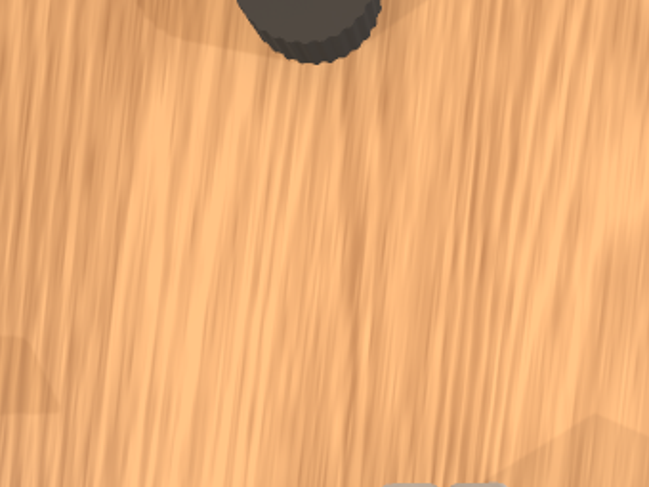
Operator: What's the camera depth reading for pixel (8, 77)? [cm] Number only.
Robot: 15.8
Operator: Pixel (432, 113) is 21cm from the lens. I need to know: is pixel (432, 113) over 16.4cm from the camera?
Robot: Yes
